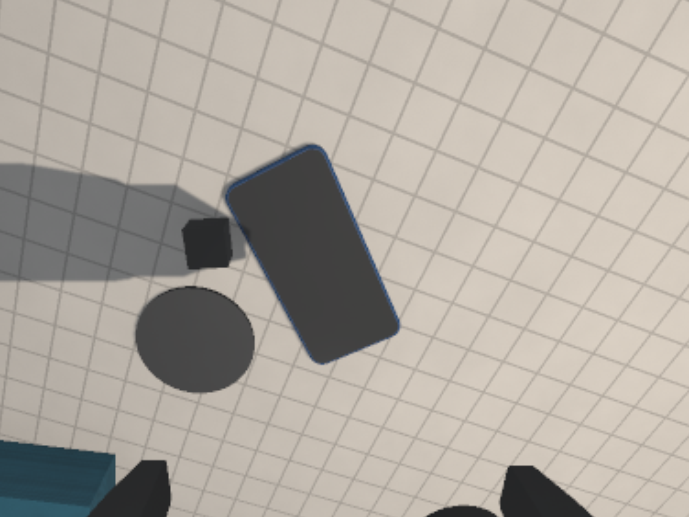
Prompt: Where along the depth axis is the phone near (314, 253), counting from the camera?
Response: 333 millimetres

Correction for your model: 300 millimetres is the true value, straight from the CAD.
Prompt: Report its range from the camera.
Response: 300 millimetres

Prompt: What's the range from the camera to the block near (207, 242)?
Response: 275 millimetres

